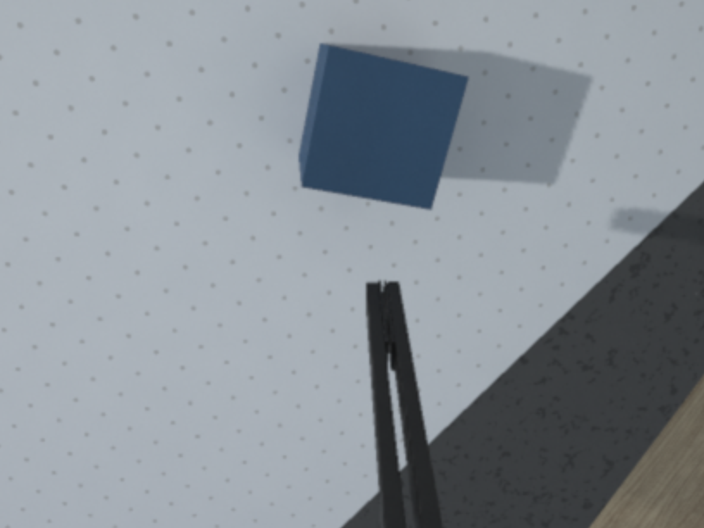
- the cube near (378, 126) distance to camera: 16.4 cm
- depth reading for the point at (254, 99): 20 cm
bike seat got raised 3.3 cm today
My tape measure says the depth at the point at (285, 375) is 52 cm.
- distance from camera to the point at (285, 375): 52 cm
